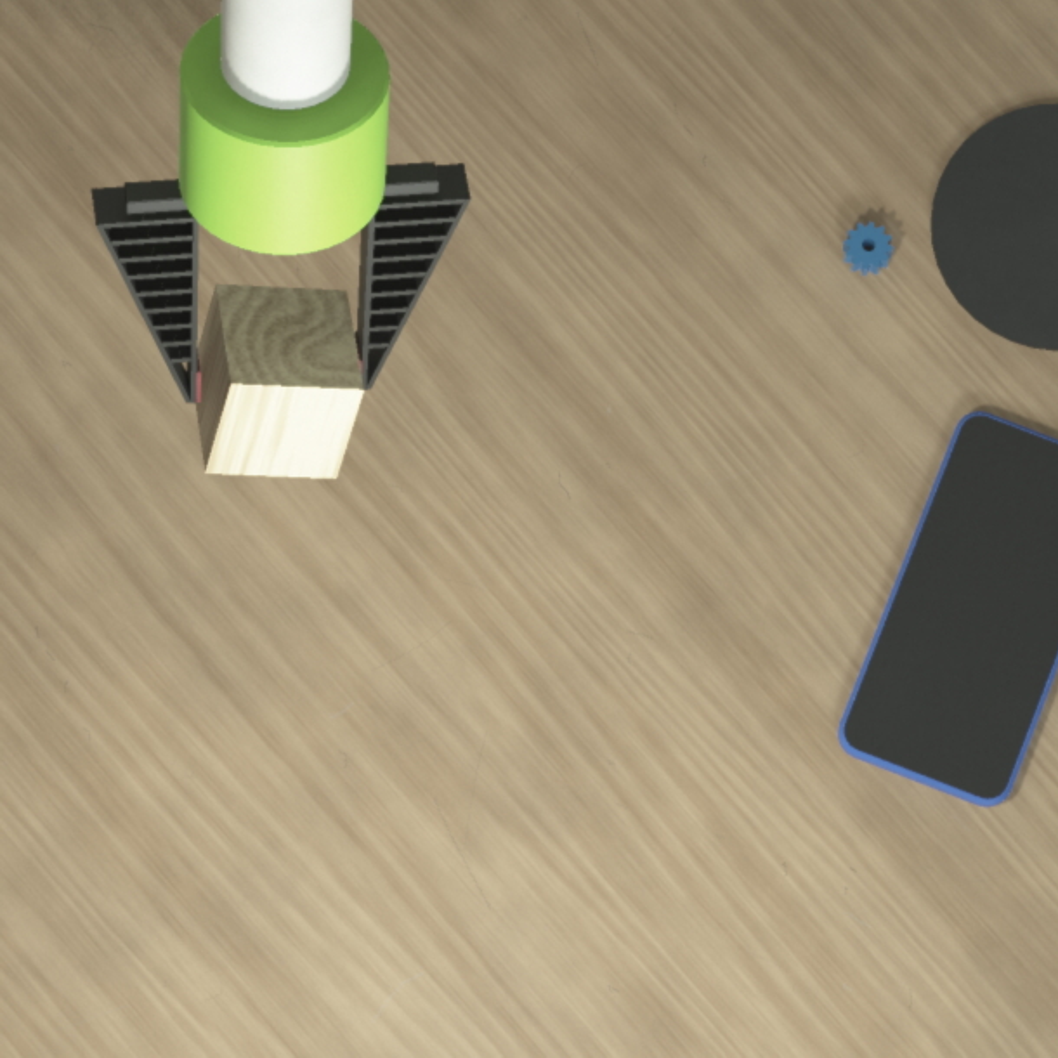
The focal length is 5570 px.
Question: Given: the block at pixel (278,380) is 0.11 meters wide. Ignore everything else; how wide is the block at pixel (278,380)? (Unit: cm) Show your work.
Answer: Real span ≈ 11.0 cm, as given
Answer: 11.0 cm
